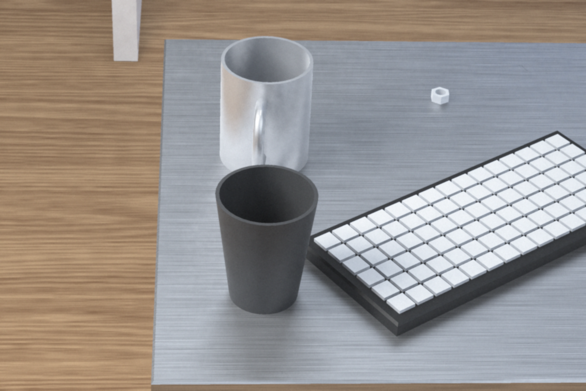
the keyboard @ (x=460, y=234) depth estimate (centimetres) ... 127.4
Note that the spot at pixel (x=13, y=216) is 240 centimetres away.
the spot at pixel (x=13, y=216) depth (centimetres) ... 240
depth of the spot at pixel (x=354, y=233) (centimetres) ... 129.5
